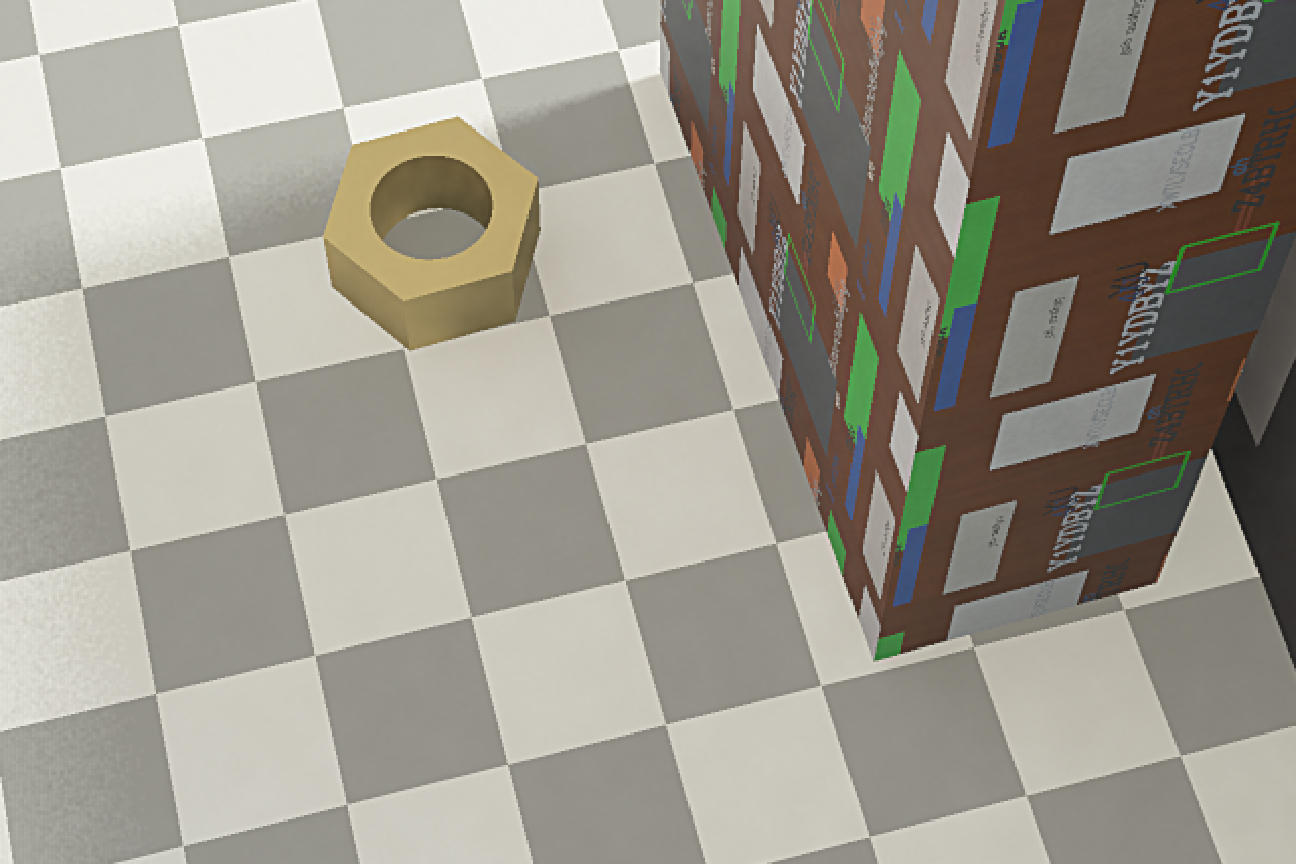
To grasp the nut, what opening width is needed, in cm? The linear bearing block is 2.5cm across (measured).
2.8cm
